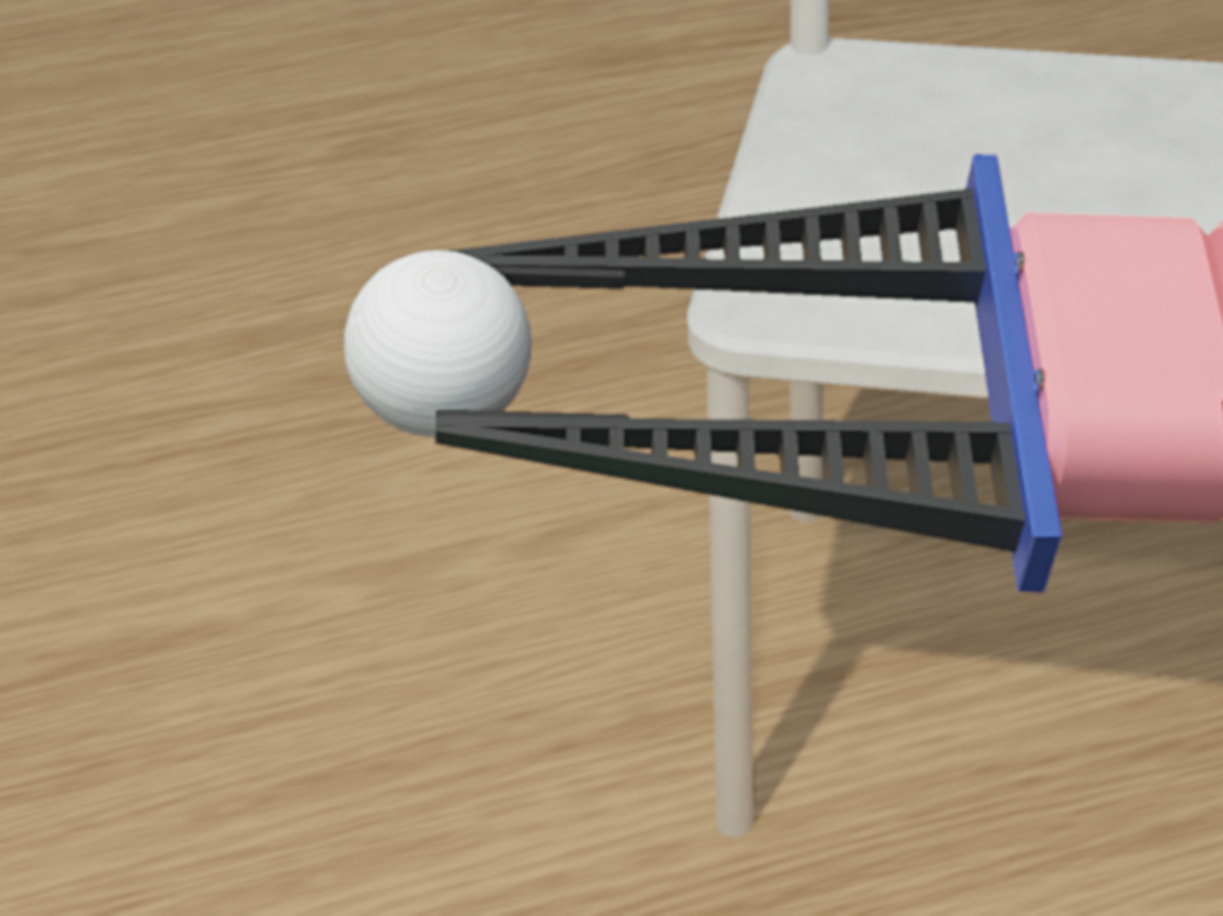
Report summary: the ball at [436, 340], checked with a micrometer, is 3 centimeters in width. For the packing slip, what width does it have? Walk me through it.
Real span = 3.0 cm (your figure)
So the width is 3.0 cm.
